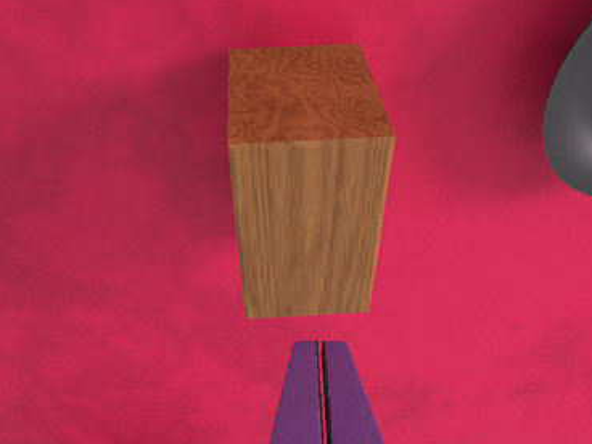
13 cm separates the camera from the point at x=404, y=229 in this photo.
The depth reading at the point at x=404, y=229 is 13 cm.
